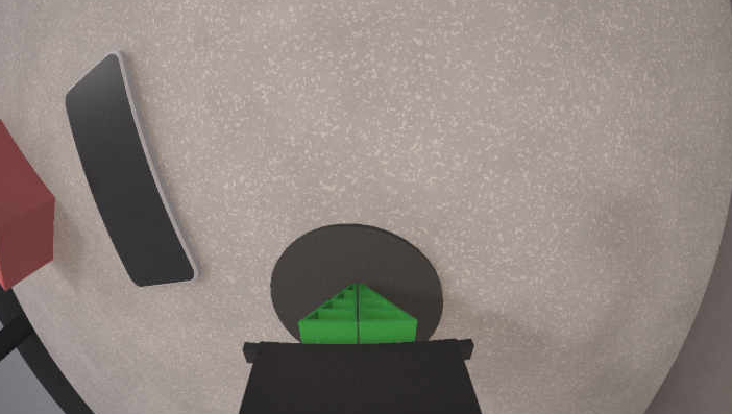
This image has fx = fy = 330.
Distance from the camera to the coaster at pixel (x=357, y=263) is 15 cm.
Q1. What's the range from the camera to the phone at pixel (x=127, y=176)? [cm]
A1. 15 cm

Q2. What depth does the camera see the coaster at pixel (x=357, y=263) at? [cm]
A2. 15 cm

